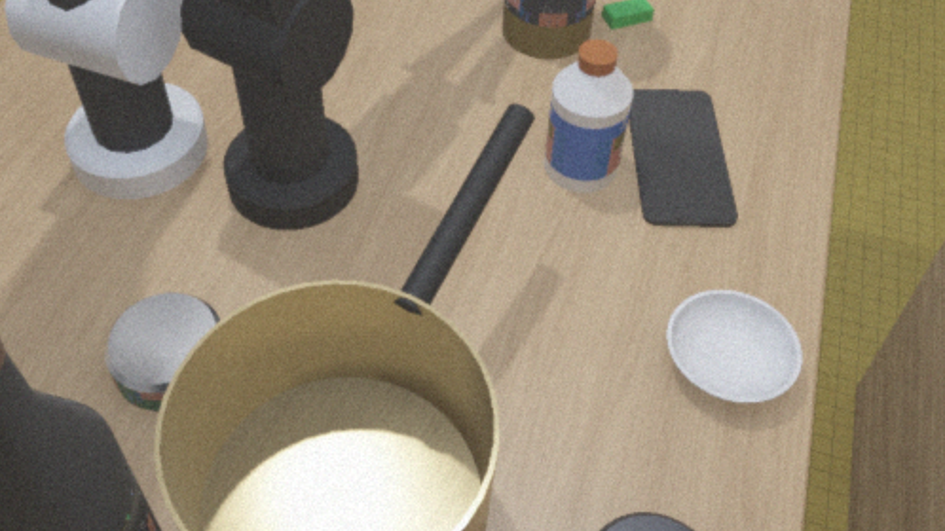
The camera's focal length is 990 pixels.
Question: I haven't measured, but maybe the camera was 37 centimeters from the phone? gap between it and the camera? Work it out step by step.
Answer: Physical span ≈ 7.7 cm
Endpoints: (637, 164), (723, 152)
Apparent span = sqrt((723 - 637)^2 + (164 - 152)^2) = 87 px
Depth = focal length * physical span / apparent span = 990 * 7.7 / 87 = 87.6 cm
